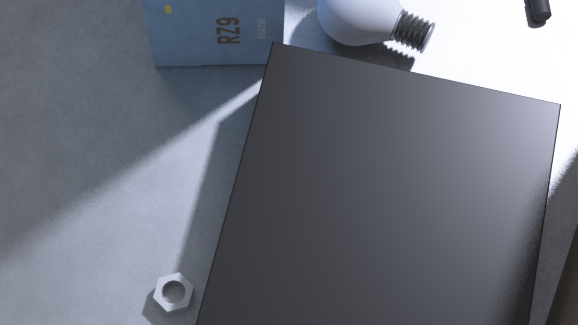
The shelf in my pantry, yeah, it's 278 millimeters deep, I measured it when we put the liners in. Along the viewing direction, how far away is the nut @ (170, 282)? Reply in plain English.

Approximately 471 millimeters.

